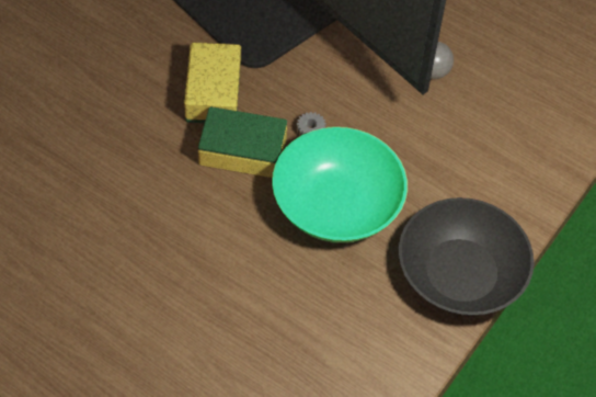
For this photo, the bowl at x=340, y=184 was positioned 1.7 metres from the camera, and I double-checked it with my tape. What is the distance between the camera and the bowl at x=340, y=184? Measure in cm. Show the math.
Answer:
Depth ≈ 170.0 cm (your figure)
So the depth is 170.0 cm.
